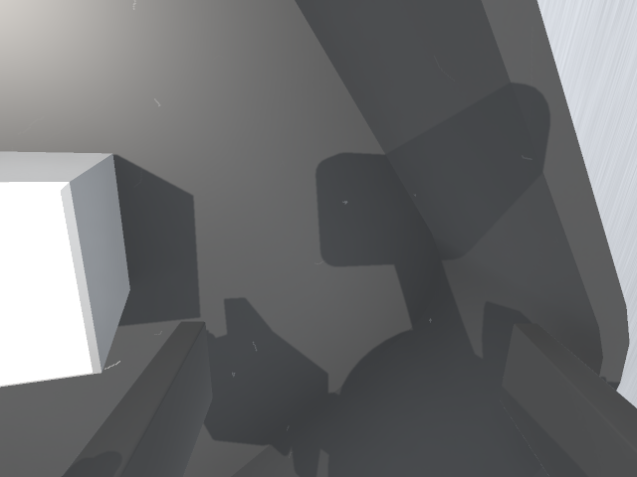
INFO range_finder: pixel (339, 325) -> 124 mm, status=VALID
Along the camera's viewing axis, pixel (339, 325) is 124 mm out.
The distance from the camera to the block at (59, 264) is 59 mm.
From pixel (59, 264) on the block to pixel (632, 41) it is 175 mm.
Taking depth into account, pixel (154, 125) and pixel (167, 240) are 29 mm apart.
